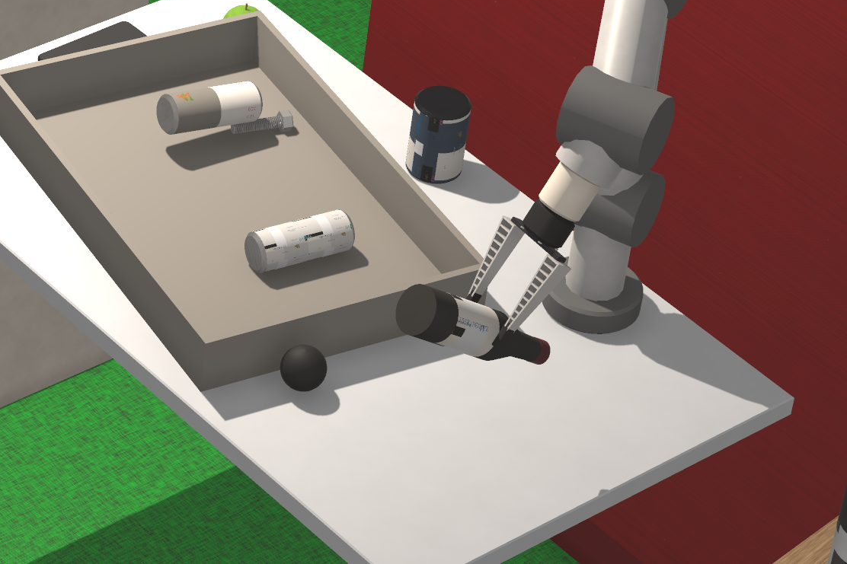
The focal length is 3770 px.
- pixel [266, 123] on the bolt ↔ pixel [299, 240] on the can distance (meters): 0.29
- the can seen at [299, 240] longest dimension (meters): 0.14
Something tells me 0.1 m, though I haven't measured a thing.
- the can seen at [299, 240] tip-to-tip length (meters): 0.14
